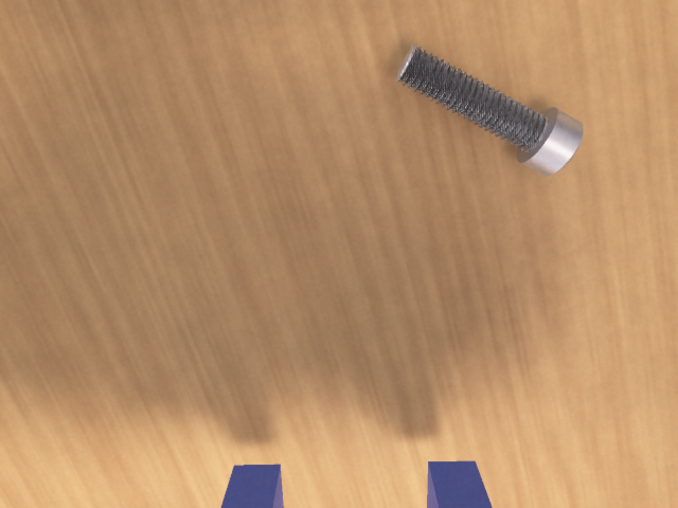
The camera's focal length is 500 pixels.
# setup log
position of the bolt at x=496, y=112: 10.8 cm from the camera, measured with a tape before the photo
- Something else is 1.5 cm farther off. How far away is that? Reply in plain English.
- That would be 12.3 cm.
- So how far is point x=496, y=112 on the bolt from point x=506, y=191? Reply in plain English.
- 2.3 cm
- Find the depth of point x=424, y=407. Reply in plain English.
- That's 14.1 cm.
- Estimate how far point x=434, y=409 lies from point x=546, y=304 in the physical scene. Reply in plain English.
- Straight line: 4.2 cm.
